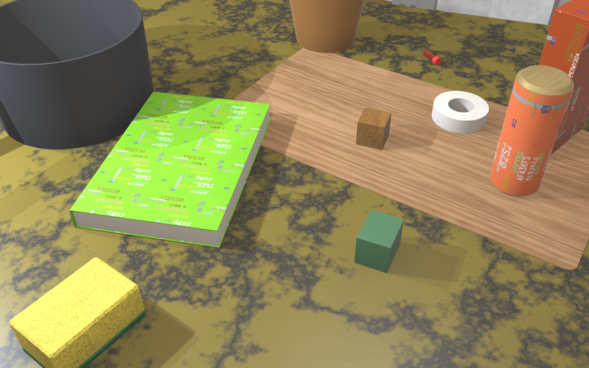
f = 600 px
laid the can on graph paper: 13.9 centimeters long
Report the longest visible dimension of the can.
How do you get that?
Physical size ~ 13.9 cm (from the question)
So the length is 13.9 cm.
